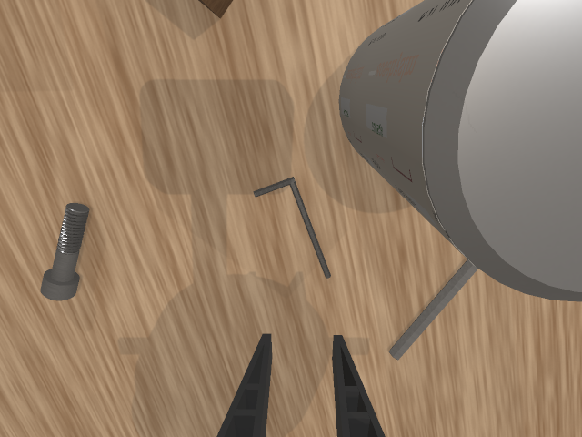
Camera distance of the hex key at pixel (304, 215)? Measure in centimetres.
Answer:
19.2 cm
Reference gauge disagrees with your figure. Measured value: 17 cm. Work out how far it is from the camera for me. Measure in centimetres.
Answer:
17 cm
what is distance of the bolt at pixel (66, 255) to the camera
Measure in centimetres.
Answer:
16.5 cm
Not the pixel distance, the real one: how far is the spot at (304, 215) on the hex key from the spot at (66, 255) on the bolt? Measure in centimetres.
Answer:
9.9 cm
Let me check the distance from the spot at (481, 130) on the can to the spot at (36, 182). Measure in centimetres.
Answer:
17.2 cm
